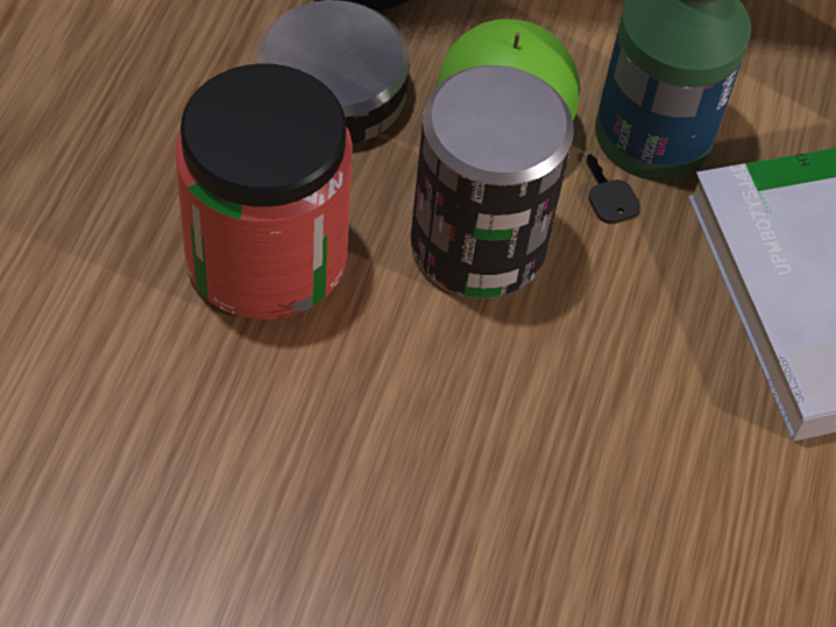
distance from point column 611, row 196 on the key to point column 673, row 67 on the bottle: 9.7 cm
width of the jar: 8.1 cm
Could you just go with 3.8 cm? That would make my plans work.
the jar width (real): 8.1 cm
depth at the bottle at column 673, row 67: 84 cm
